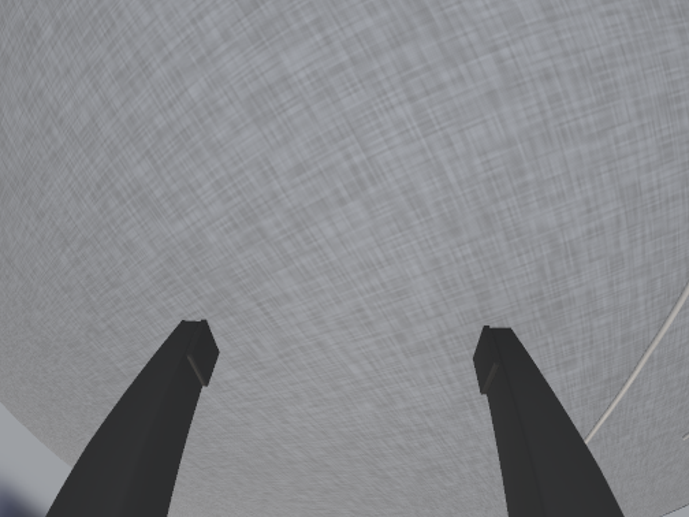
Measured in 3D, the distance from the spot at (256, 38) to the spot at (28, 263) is 18 cm.
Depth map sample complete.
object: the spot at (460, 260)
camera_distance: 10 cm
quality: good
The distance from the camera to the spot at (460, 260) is 10 cm.
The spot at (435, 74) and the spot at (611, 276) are 8 cm apart.
